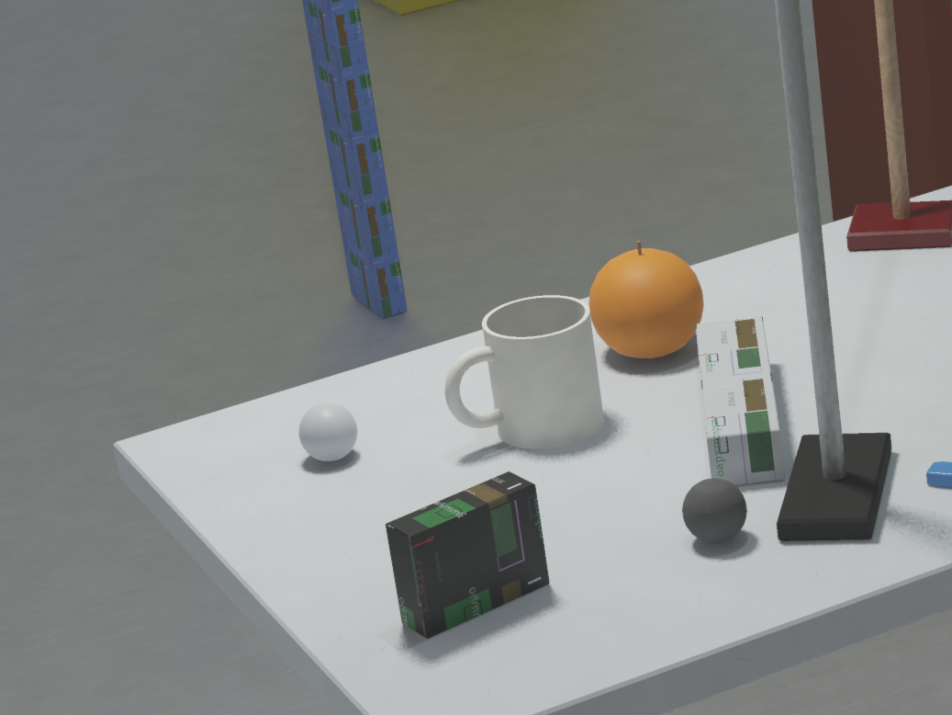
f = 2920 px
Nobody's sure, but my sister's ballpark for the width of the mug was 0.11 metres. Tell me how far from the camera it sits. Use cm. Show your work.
Physical size ≈ 10.2 cm
Endpoints: (445, 385), (595, 365)
Size in pixels = √((595 − 445)² + (385 − 365)²) = 151 px
Depth = focal length × physical size ÷ size in pixels = 2920 × 10.2 ÷ 151 = 197.2 cm
